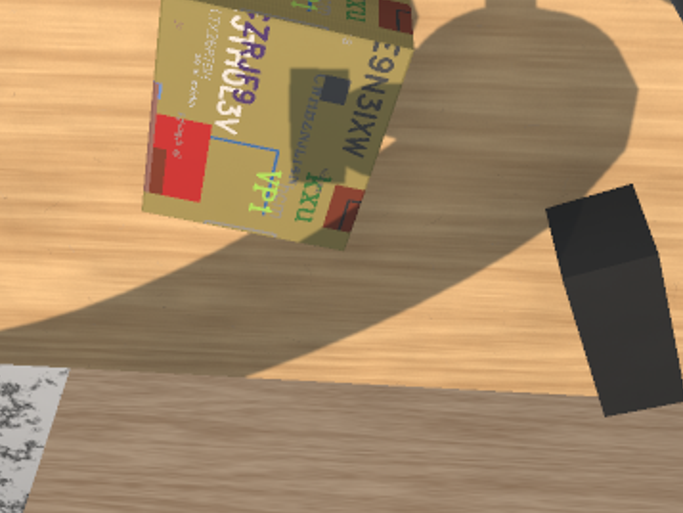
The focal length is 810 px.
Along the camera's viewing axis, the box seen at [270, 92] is 25.6 centimetres out.
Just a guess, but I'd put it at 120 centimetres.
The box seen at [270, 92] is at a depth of 25.6 centimetres.
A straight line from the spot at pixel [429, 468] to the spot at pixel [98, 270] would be 48.8 centimetres long.
